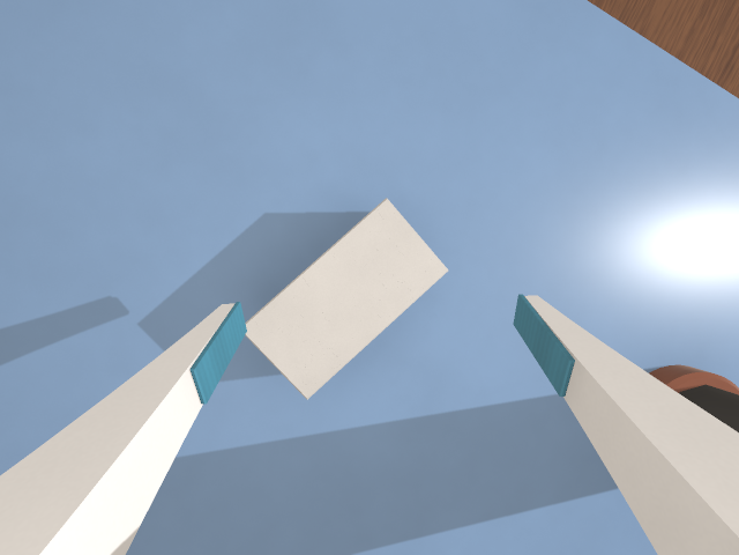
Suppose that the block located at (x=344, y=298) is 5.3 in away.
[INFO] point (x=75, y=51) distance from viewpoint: 6.1 in
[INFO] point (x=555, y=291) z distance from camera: 7.2 in
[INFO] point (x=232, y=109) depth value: 6.4 in
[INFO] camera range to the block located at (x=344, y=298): 5.3 in
